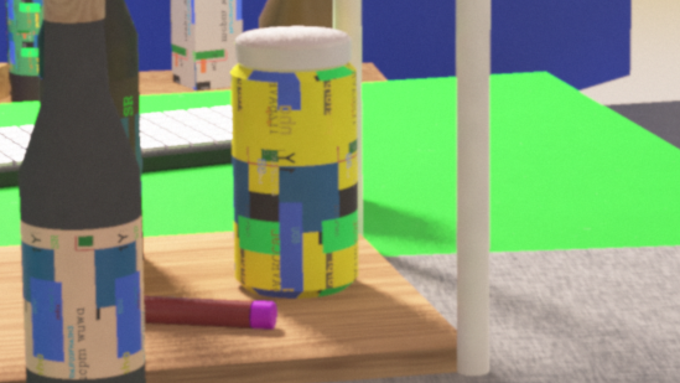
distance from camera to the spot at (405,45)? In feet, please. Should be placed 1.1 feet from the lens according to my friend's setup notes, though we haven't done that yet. About 19.8 feet.
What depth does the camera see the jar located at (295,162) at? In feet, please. About 5.2 feet.
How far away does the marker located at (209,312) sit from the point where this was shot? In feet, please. About 5.1 feet.
